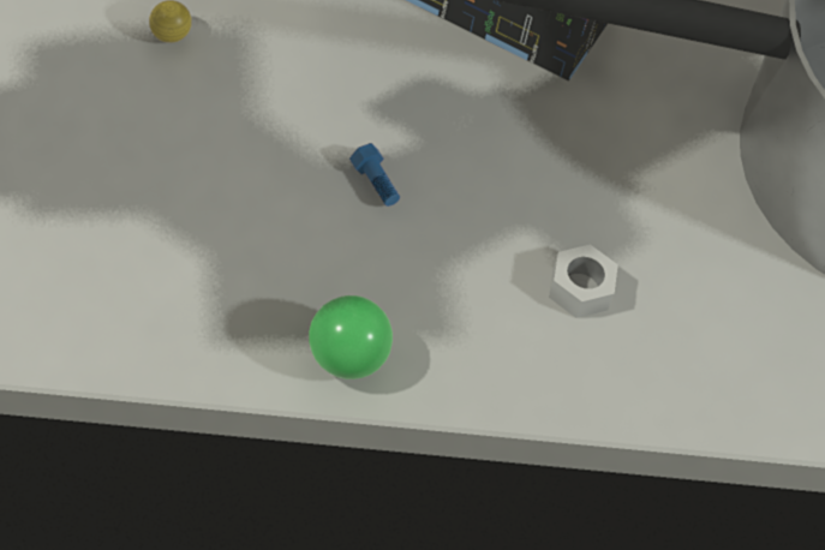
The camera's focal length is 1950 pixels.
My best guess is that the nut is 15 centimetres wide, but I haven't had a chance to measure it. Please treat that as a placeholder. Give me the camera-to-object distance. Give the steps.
True span ≈ 3.3 cm
Opposite edges: (551, 277), (614, 286)
Apparent span = √((614 − 551)² + (286 − 277)²) = 64 px
Distance from the camera = focal length × true span / apparent span = 1950 × 3.3 / 64 = 100.5 cm
